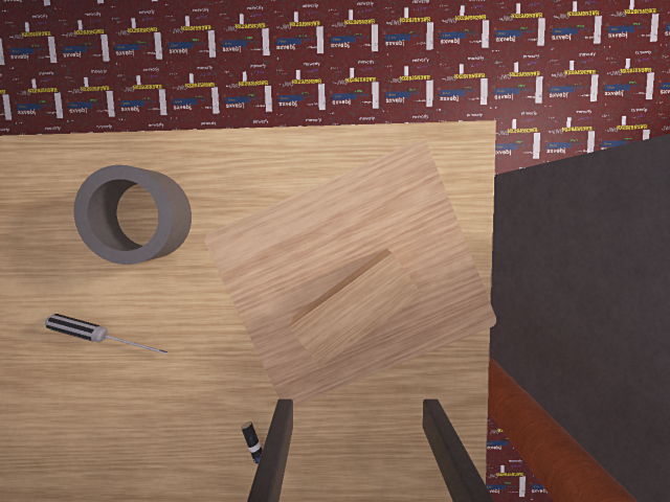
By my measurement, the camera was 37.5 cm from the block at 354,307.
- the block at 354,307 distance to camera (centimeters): 37.5
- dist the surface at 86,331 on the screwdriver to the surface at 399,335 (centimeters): 37.7
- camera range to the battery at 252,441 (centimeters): 42.8
